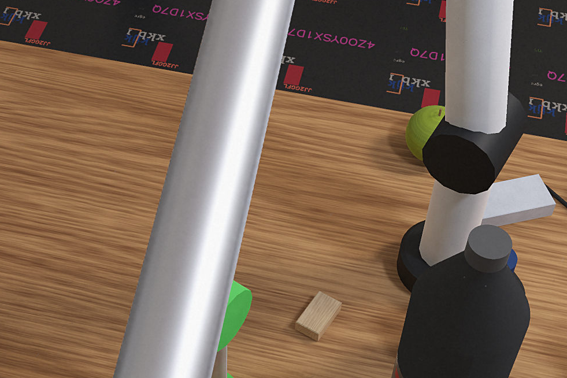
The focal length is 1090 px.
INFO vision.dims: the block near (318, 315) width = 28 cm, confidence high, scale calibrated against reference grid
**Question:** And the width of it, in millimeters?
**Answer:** 28 cm can't be right. It looks like about 28 millimeters.

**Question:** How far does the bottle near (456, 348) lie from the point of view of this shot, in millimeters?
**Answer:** 782 millimeters or so.

